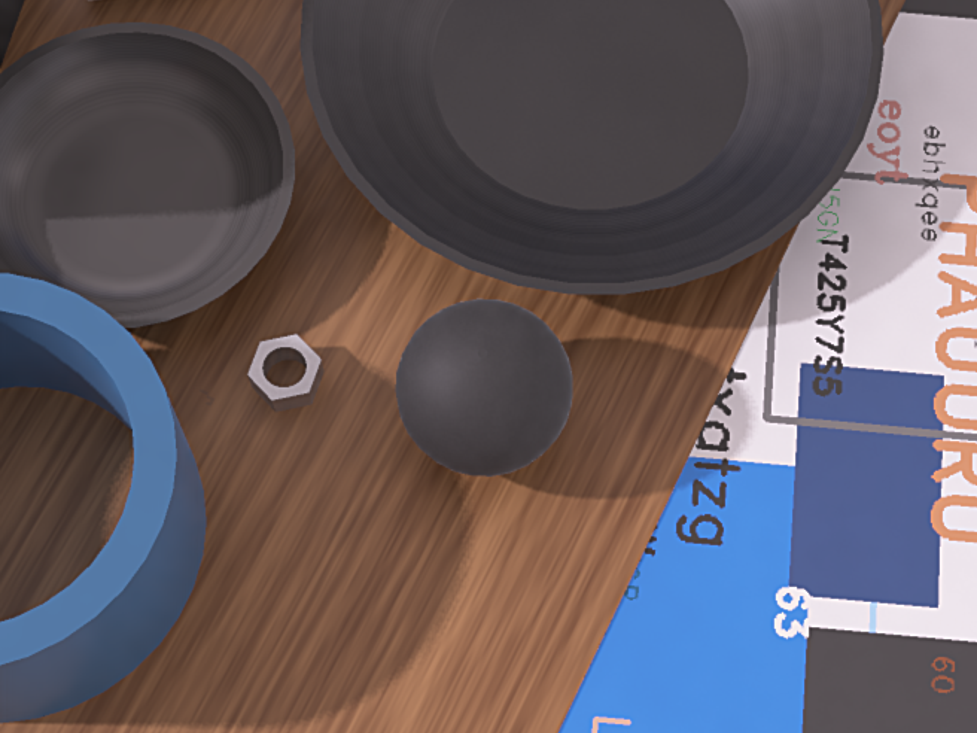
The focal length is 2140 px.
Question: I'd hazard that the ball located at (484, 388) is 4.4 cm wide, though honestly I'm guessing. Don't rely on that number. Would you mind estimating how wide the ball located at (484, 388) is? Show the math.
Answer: Distance from the camera ~ 50.6 cm
Edge pixels: (396, 388), (571, 388)
Span in the image = 571 - 396 = 175 px
Physical span = distance from the camera * span in the image / focal length = 50.6 * 175 / 2140 = 4.1 cm
